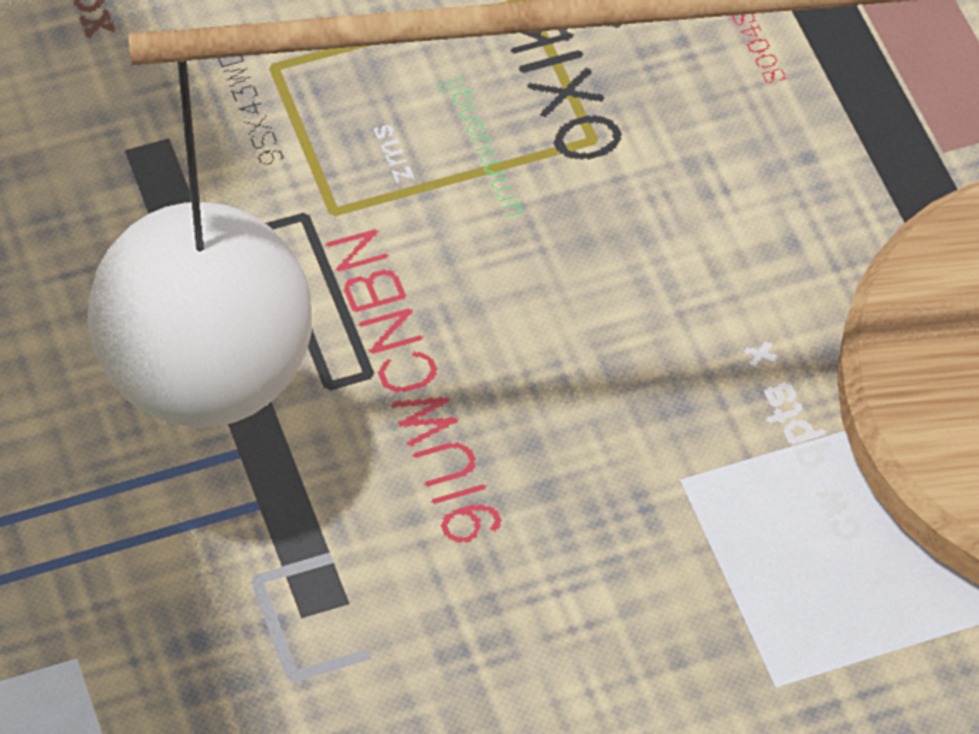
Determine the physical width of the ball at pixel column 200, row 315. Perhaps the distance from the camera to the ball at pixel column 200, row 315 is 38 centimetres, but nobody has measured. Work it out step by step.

Depth: about 55.7 cm
Endpoints: (121, 235), (278, 393)
Span in the image = sqrt((278 - 121)^2 + (393 - 235)^2) = 223 px
Focal length: about 3180 px
Real span = depth * span in the image / focal length = 55.7 * 223 / 3180 = 3.9 cm
